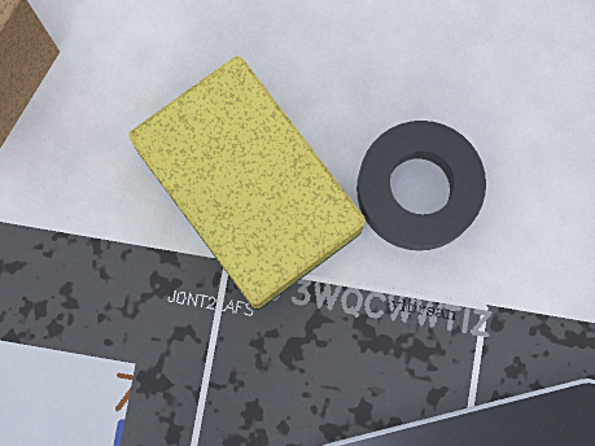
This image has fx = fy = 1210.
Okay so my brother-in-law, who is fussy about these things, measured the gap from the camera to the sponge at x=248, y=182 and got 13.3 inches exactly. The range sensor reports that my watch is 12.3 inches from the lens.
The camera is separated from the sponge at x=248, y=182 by 13.3 inches.
